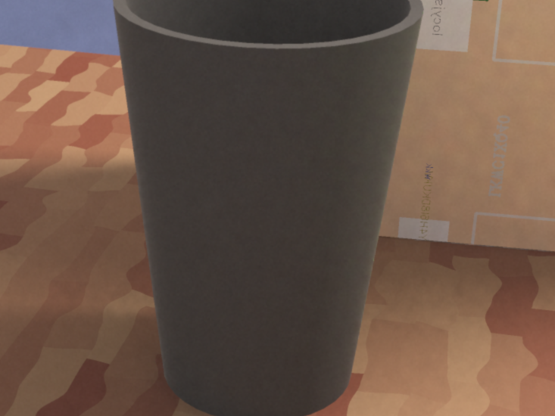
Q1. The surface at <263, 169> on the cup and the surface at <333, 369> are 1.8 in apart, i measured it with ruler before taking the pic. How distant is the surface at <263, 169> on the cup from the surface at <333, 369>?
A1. 1.8 in

